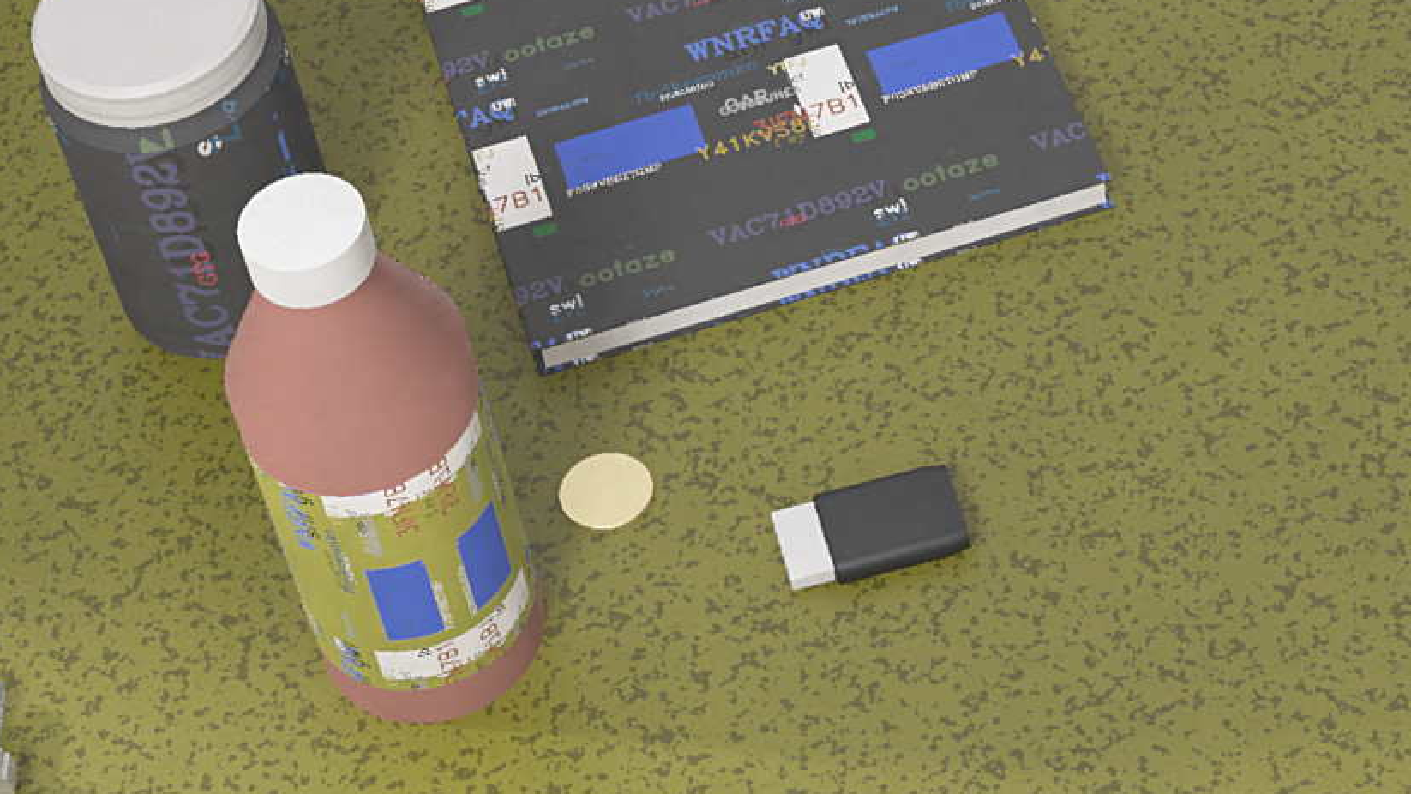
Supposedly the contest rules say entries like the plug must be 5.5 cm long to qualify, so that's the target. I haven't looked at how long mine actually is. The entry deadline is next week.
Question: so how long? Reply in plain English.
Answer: The longest visible dimension of the plug is 4.7 cm.

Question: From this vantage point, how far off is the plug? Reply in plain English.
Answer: Relative to the camera, the plug sits at a depth of 97.1 cm.

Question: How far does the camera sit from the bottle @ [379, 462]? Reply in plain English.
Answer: Along the camera's viewing axis, the bottle @ [379, 462] is 88.6 cm out.

